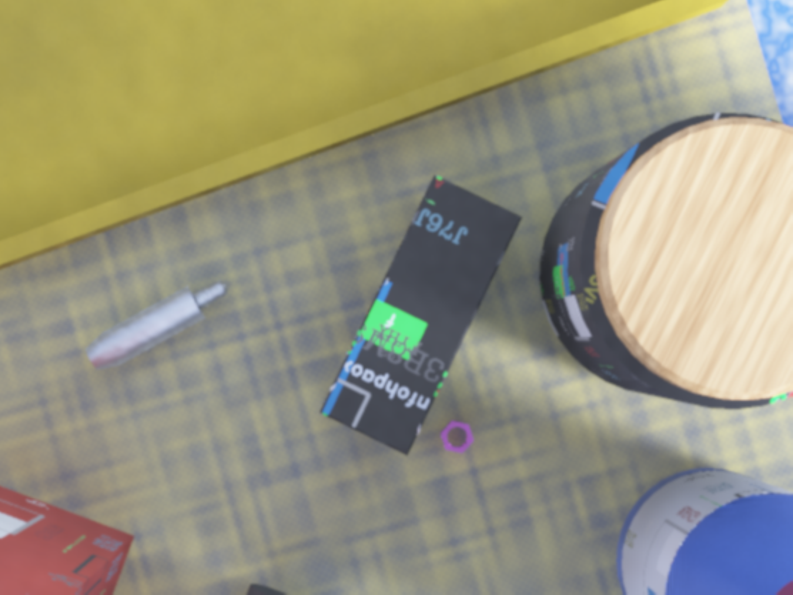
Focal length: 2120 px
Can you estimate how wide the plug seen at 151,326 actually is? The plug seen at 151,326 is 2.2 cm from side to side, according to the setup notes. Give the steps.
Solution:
Physical size = 2.2 cm (as stated)
So the width is 2.2 cm.
